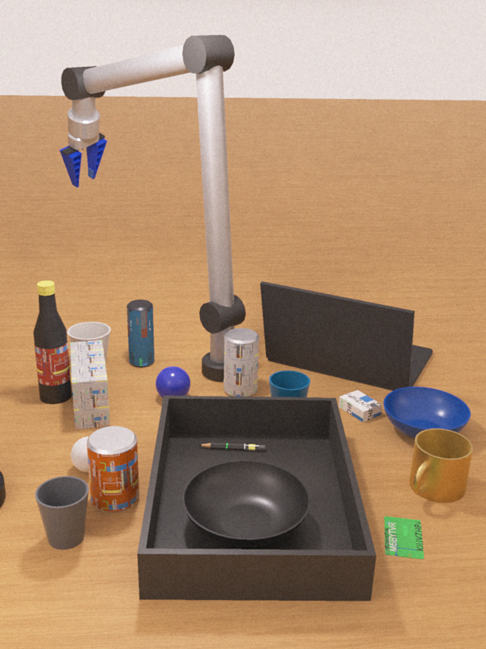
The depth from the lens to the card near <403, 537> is 1092mm.
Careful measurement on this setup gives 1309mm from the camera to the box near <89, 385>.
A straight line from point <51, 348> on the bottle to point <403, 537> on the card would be 697mm long.
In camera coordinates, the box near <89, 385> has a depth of 1309mm.
